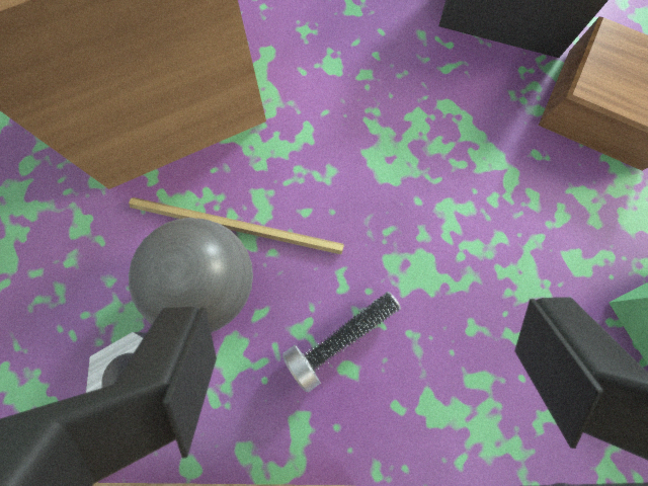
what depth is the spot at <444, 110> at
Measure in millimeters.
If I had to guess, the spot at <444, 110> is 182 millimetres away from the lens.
166 millimetres
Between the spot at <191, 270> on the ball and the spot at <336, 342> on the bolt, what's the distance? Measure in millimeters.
53 millimetres
